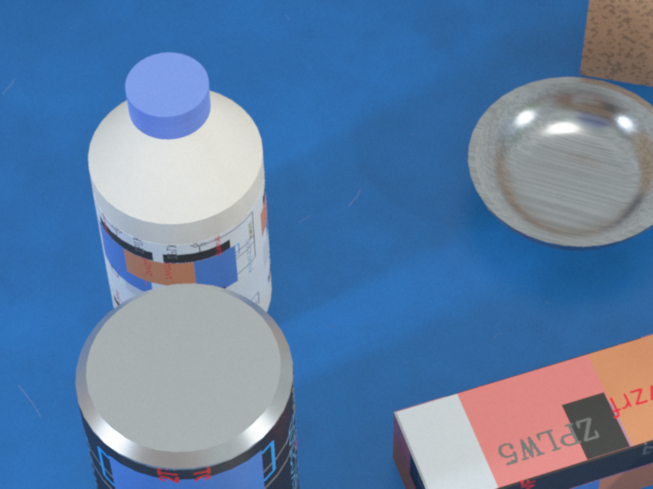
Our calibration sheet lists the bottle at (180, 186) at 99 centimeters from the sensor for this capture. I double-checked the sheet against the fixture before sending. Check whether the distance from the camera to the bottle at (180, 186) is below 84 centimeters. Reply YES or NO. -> NO
